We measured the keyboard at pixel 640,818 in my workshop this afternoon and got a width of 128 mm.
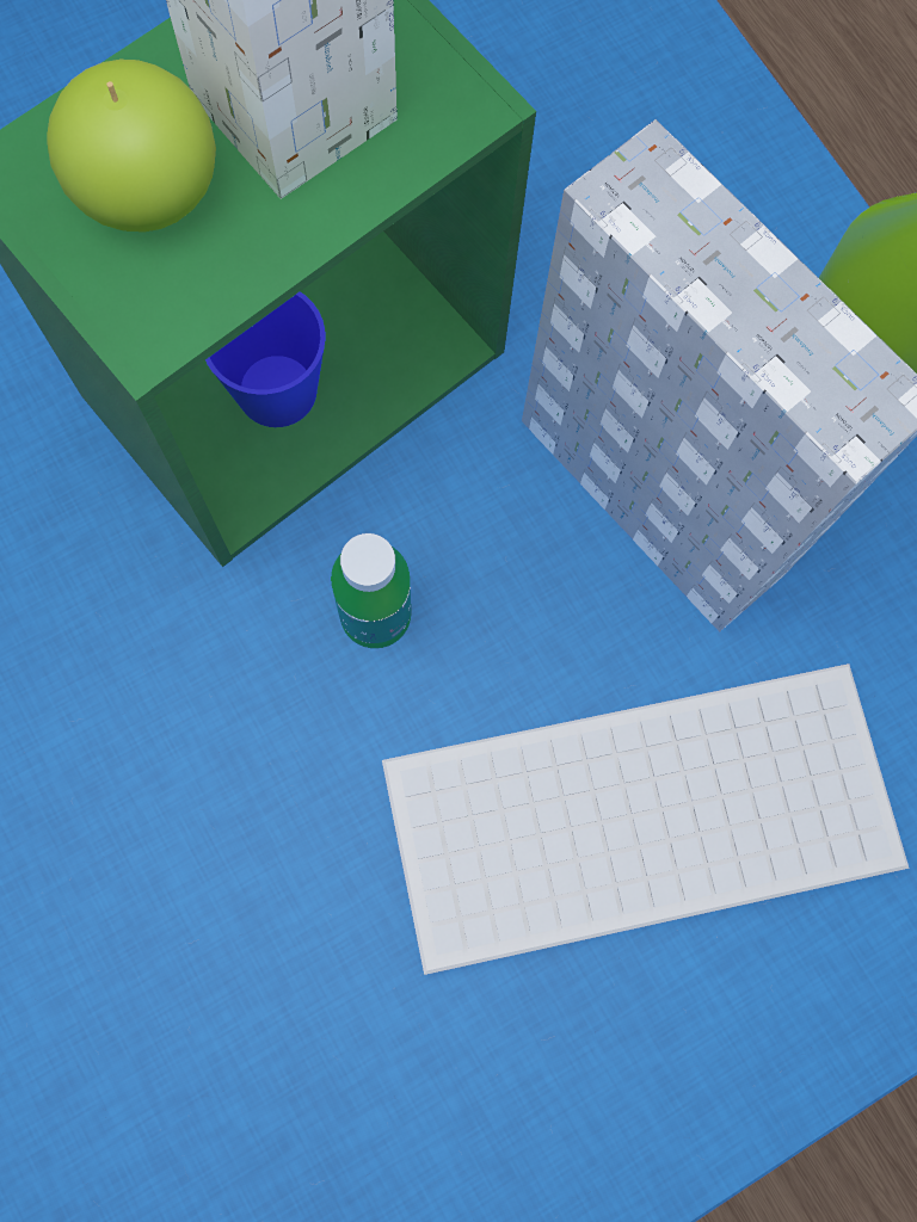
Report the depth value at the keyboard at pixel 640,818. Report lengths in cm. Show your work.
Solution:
Real span = 12.8 cm (as stated)
Opposite edges: (620, 711), (666, 920)
Span in pixels = √((666 - 620)² + (920 - 711)²) = 214 px
Focal length ≈ 1300 px
Distance from the camera = focal length × real span / span in pixels = 1300 × 12.8 / 214 = 77.8 cm
